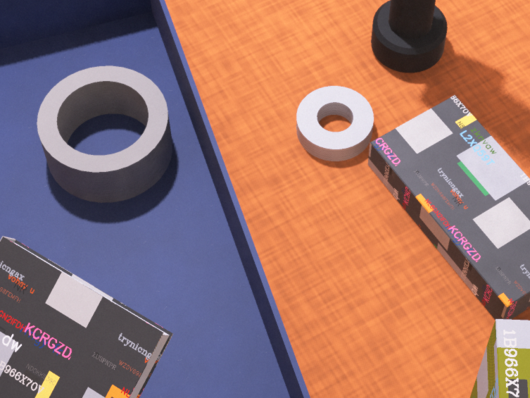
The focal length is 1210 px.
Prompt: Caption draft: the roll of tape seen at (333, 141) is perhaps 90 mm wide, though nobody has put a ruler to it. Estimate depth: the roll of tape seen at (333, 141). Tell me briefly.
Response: Somewhere near 1048 mm.

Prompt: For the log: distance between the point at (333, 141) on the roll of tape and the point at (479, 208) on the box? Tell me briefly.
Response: Around 143 mm.

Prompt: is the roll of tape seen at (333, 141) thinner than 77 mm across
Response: Yes.

